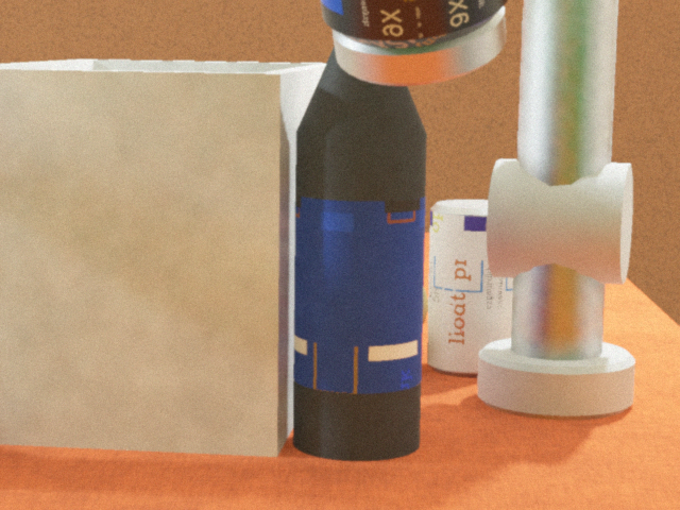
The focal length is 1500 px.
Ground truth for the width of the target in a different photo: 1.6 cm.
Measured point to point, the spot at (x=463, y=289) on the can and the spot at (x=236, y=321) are 25.1 cm apart.
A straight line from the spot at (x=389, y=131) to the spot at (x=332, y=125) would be 3.2 cm long.
